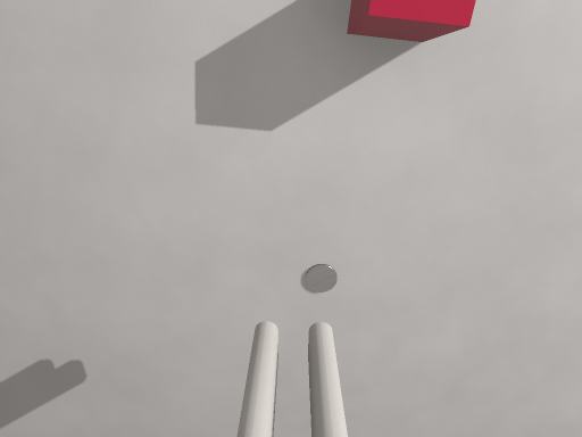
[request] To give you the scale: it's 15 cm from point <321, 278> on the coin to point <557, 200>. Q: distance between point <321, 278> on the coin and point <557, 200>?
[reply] 15 cm
